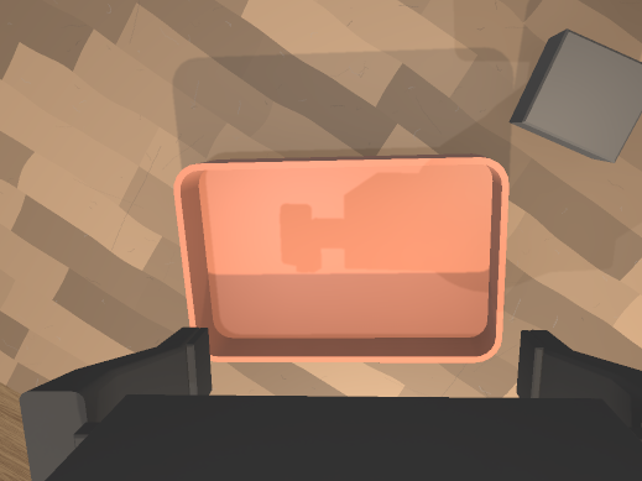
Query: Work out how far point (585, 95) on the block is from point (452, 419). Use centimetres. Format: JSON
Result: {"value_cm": 16.2}
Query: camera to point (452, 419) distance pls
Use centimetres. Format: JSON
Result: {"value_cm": 9.4}
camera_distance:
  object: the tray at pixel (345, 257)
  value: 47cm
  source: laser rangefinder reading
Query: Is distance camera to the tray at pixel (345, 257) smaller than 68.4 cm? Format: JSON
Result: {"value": true}
